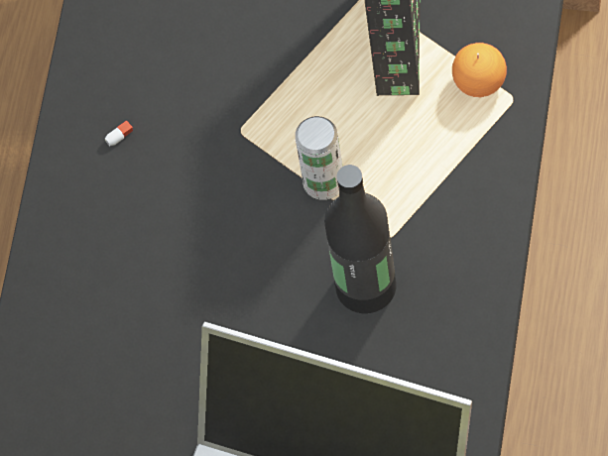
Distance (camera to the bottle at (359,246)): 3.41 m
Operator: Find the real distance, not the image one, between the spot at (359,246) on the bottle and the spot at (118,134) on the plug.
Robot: 0.39 m
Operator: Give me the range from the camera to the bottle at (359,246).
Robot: The depth is 3.41 m.
